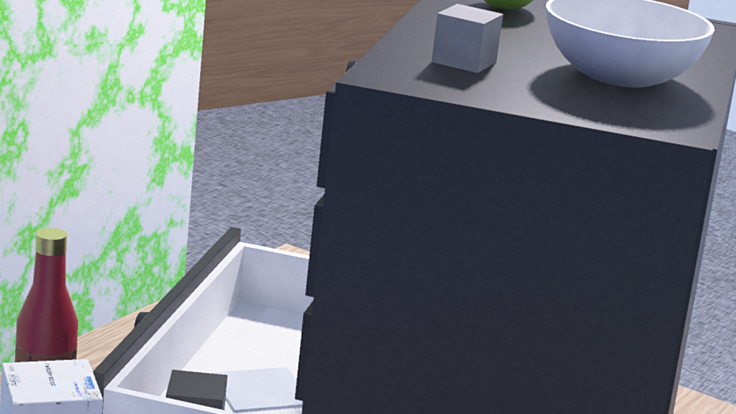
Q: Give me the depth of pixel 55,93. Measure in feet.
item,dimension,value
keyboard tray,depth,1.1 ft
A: 7.1 ft
